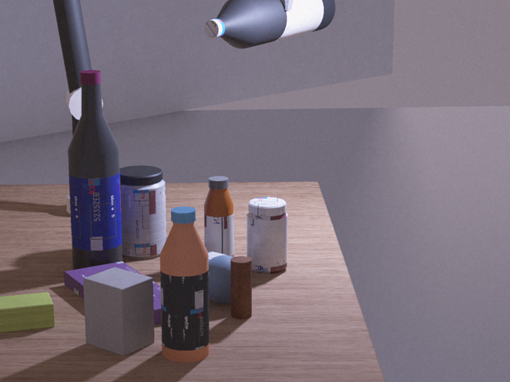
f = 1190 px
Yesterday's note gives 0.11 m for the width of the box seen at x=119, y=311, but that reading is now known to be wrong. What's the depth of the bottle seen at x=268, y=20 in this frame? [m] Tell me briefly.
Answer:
Approximately 2 m.
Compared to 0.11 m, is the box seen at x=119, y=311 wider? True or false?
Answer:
false
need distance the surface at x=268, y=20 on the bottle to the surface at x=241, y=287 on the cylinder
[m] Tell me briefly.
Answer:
0.6 m
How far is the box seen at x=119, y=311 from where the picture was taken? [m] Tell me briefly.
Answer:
It's roughly 1.46 m from the lens.
